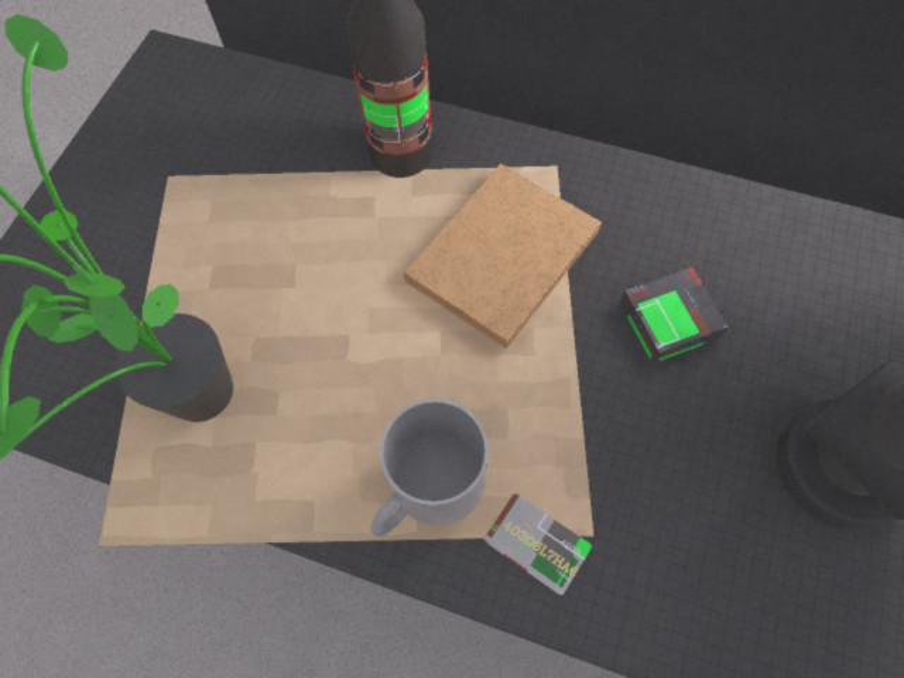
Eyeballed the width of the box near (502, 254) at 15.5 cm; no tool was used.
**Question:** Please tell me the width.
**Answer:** 13.9 cm.

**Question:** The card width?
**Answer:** 5.2 cm.

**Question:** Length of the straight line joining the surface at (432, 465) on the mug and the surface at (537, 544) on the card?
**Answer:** 12.3 cm.

